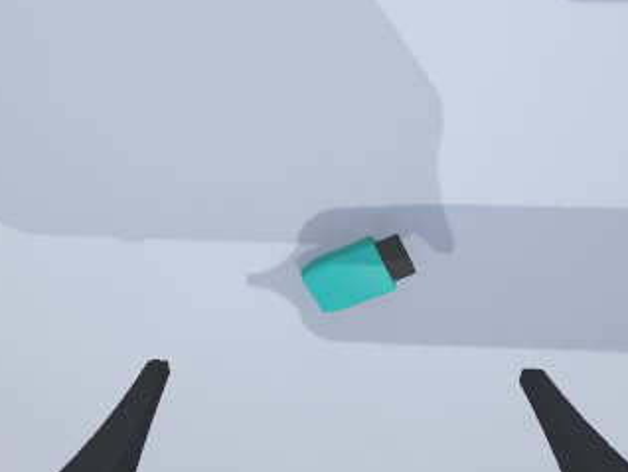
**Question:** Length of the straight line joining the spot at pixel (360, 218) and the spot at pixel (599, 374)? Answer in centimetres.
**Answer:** Approximately 12.9 cm.

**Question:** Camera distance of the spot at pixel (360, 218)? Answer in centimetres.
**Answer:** Approximately 16.5 cm.

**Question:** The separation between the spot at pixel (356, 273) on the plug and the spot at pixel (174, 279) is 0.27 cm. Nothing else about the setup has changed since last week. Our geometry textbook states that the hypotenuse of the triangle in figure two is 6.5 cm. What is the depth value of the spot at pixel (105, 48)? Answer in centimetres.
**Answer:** Approximately 13.7 cm.

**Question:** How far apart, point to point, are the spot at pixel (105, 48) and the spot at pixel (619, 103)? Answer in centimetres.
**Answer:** Approximately 15.8 cm.

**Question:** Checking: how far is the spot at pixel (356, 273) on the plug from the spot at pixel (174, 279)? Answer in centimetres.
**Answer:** That 0.27 cm doesn't fit this picture. I'd estimate 7.2 cm.

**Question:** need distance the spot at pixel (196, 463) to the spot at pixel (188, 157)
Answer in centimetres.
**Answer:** Approximately 17.1 cm.

